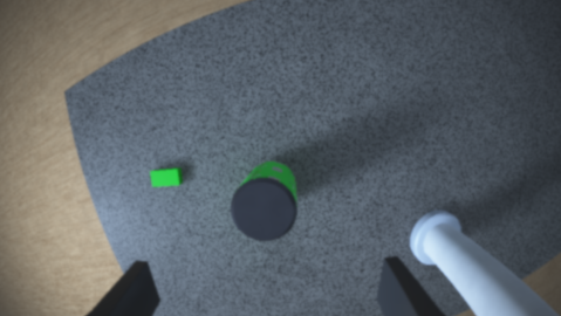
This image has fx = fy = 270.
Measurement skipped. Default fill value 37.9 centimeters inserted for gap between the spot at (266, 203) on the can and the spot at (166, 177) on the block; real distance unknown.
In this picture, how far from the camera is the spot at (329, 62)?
34.8 centimeters
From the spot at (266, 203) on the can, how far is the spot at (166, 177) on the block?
19 centimeters
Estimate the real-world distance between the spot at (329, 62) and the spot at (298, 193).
18.9 centimeters
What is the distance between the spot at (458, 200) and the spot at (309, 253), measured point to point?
25.9 centimeters
